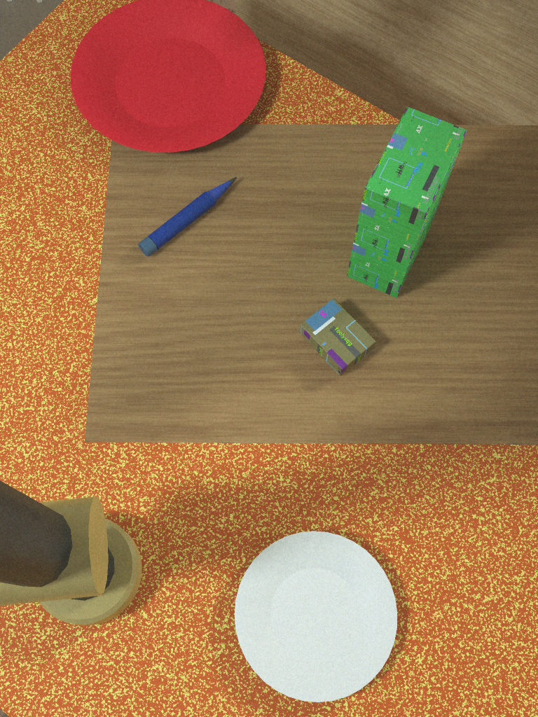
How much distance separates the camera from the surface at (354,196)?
0.9 meters.
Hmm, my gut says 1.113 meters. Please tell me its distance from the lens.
0.9 meters.
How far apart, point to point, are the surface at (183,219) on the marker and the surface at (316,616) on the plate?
0.439 meters.
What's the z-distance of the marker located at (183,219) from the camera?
0.869 meters.
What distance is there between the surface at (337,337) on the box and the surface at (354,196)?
0.187 meters.
